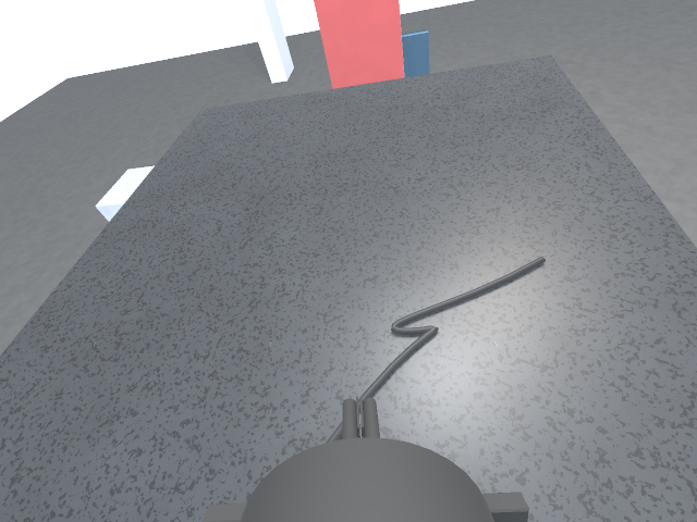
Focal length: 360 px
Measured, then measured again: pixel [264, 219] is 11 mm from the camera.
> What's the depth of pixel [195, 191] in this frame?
472 mm
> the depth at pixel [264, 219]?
It looks closer to 404 mm, so I'd double-check that 11 mm.
